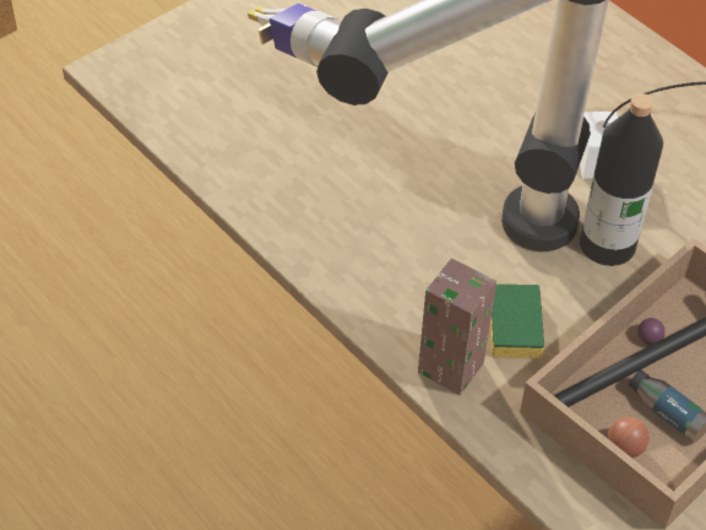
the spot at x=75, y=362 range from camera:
3.3 m.
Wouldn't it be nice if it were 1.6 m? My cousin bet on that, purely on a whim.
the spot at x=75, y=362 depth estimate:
3.3 m.
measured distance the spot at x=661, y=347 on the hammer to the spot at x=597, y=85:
0.6 m.
